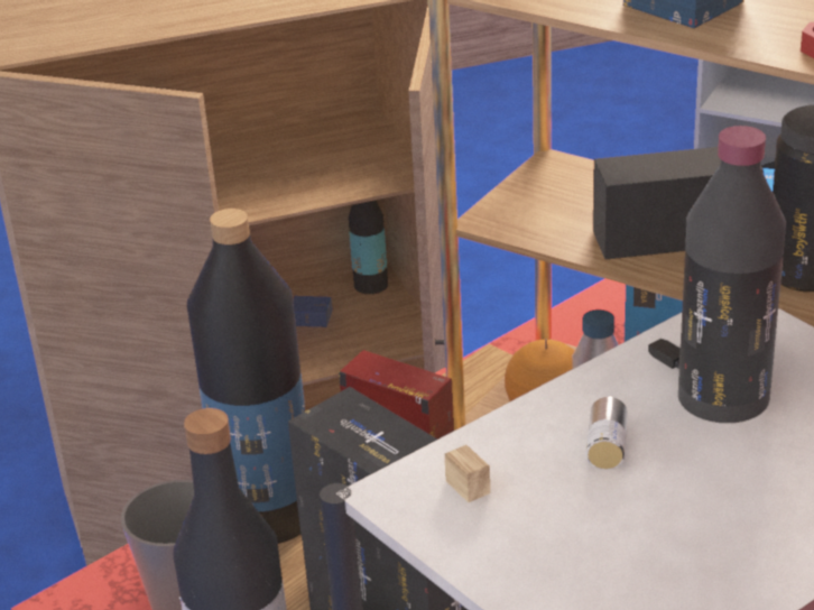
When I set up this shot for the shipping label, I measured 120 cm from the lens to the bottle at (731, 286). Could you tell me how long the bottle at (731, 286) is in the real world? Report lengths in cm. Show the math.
Distance from the camera ≈ 120.0 cm (your figure)
Opposite edges: (725, 423), (741, 126)
Apparent size = sqrt((741 - 725)^2 + (423 - 126)^2) = 297 px
Focal length ≈ 1710 px
True size = distance from the camera * apparent size / focal length = 120.0 * 297 / 1710 = 20.8 cm
